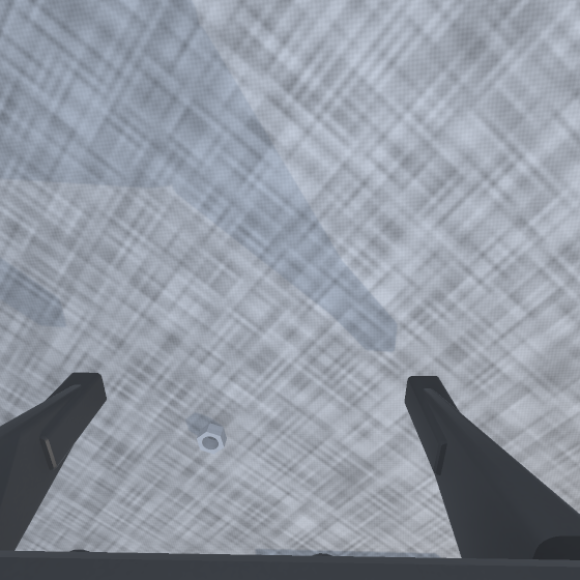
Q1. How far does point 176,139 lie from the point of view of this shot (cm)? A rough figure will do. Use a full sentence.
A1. Seen from the camera, point 176,139 lies at a depth of 11 centimeters.

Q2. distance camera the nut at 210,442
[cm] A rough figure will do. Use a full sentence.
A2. The distance from the camera to the nut at 210,442 is 14 centimeters.

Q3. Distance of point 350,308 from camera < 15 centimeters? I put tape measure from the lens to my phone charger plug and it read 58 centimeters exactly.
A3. Yep.

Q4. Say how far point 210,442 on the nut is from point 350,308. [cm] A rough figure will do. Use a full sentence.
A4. In the real scene, point 210,442 on the nut and point 350,308 are separated by 8 centimeters, point to point.

